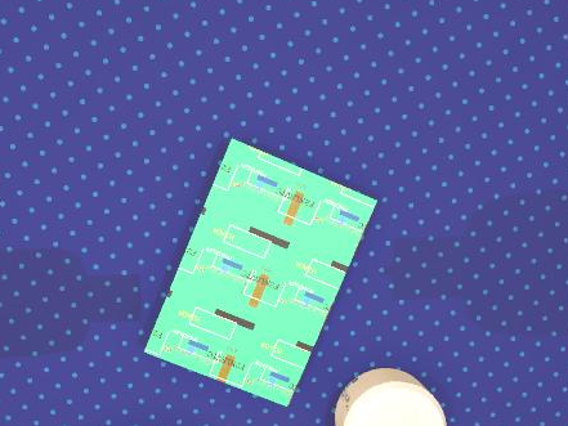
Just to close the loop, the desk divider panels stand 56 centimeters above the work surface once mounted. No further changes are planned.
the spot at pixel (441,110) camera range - 37.5 centimeters
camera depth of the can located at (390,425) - 34.6 centimeters
